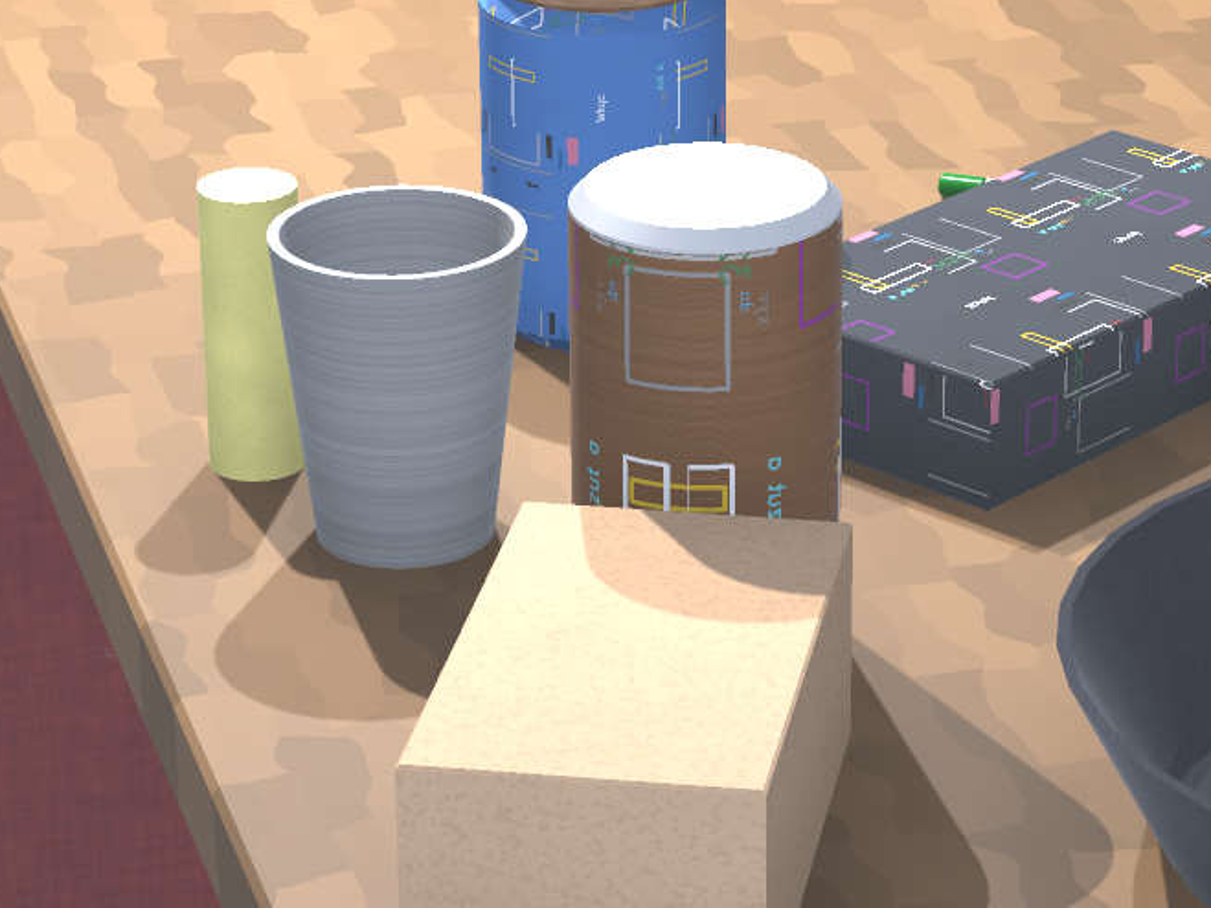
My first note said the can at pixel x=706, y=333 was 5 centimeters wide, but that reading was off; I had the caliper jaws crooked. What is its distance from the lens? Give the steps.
Actual size ≈ 6.5 cm
Opposite edges: (571, 330), (841, 333)
Size in pixels = √((841 - 571)² + (333 - 330)²) = 270 px
Focal length ≈ 4620 px
Depth = focal length × actual size / size in pixels = 4620 × 6.5 / 270 = 111.2 cm
